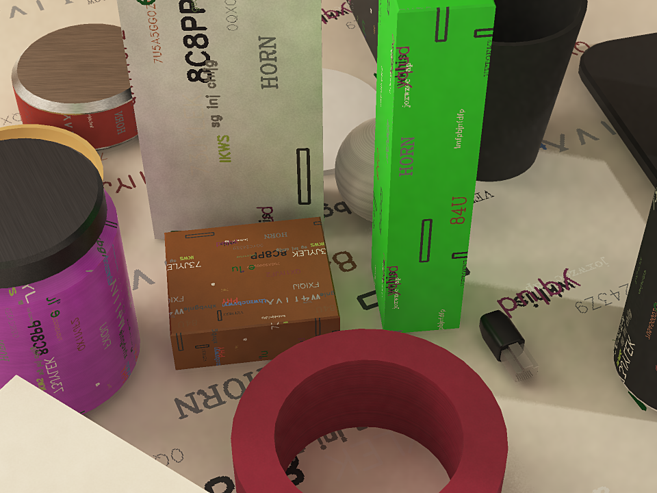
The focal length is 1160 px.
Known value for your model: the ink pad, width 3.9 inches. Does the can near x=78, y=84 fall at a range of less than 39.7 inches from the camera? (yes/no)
yes
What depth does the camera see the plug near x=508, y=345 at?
~21.4 inches
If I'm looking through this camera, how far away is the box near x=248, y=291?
~21.6 inches
